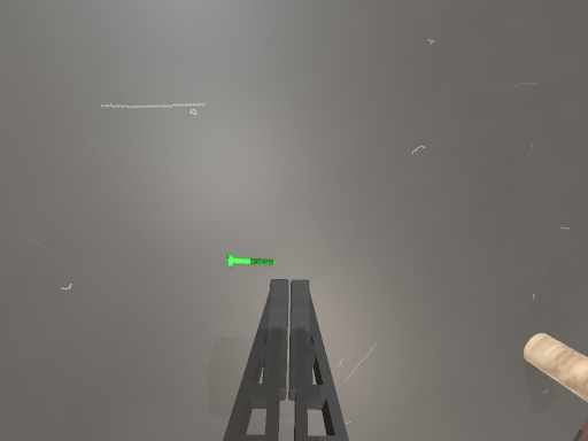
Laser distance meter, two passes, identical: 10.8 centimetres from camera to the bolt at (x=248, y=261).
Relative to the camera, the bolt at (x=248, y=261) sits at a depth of 10.8 centimetres.
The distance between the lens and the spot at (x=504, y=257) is 14.7 centimetres.
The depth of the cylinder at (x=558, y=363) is 15.2 centimetres.
